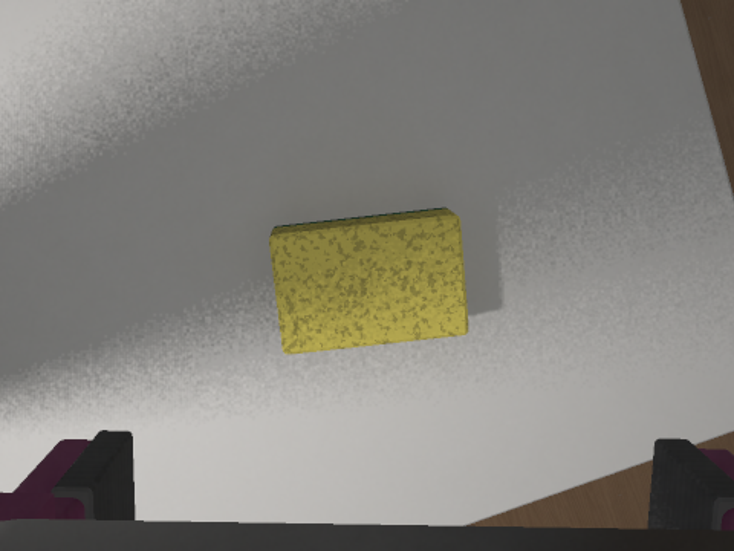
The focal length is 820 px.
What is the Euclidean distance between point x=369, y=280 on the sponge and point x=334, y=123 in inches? ~3.6 in.
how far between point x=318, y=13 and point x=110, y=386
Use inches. ~9.6 in.
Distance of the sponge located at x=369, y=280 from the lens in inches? ~17.1 in.
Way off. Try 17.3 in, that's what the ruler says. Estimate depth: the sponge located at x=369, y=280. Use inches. 17.3 in.
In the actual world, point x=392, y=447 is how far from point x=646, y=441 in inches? ~6.1 in.
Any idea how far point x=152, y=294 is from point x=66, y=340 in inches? ~2.3 in.
